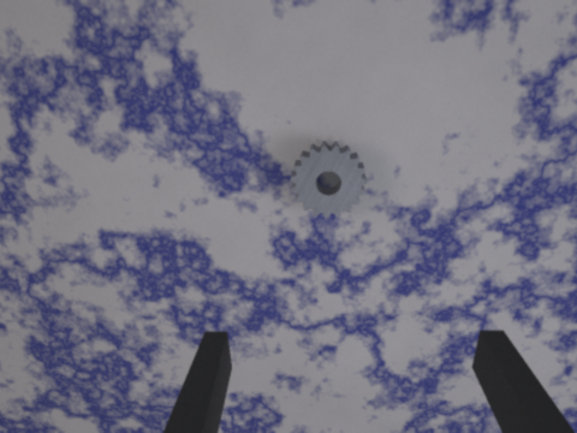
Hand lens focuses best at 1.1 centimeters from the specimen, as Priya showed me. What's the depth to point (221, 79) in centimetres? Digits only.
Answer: 20.2
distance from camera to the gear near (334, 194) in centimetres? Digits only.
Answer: 20.9
